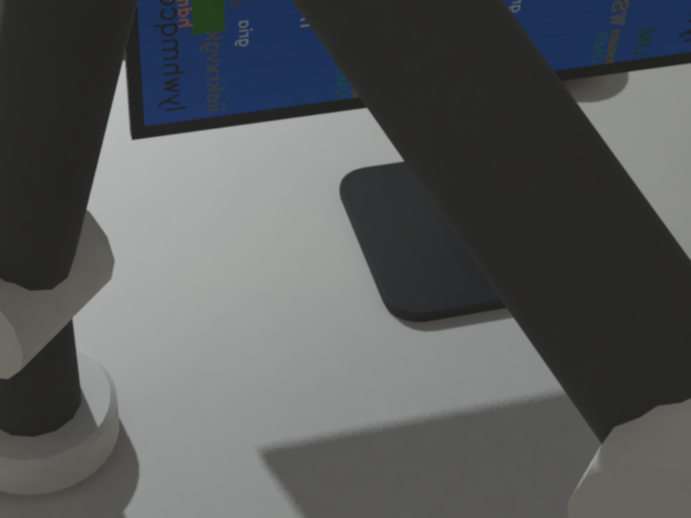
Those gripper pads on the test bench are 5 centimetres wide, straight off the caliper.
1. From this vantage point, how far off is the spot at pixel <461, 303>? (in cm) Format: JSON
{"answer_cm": 109.9}
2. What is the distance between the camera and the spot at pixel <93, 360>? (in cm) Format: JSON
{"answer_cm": 100.9}
